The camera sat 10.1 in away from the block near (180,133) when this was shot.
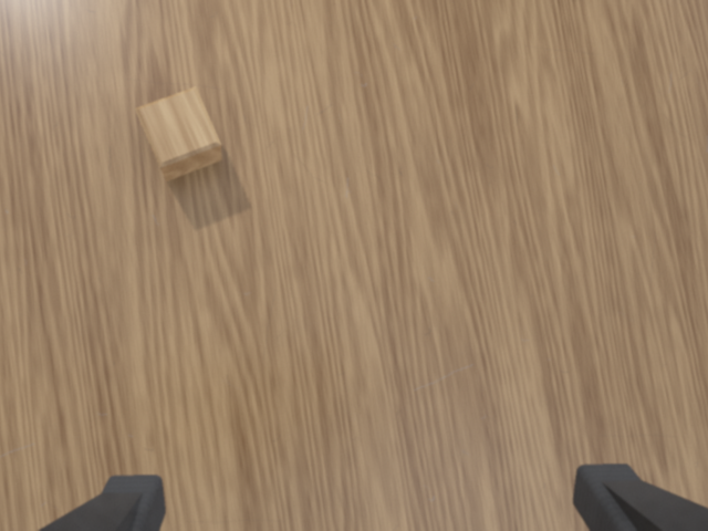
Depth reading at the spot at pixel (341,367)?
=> 11.5 in
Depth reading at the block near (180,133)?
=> 10.1 in
